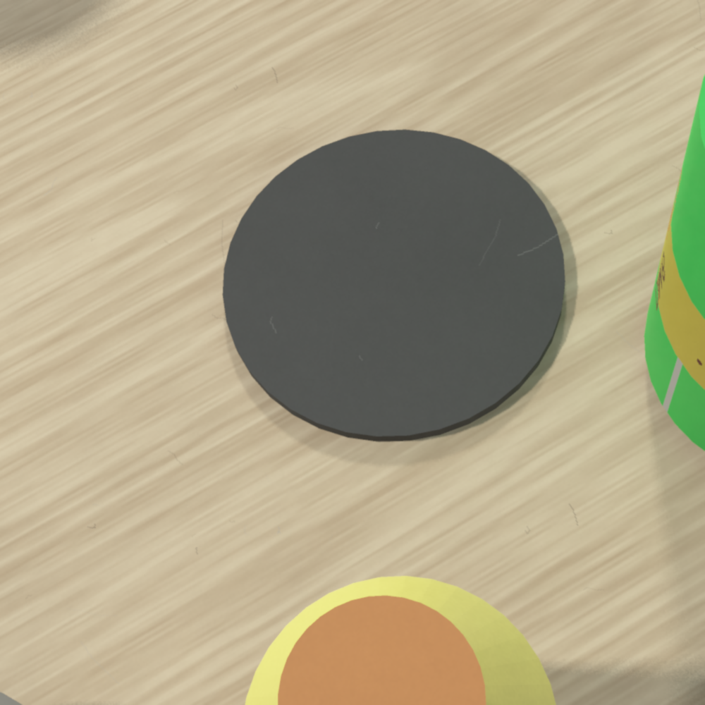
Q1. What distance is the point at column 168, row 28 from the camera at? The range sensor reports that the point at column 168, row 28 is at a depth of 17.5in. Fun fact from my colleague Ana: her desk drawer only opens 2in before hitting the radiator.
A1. 17.5in.

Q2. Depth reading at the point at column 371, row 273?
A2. 15.5in.

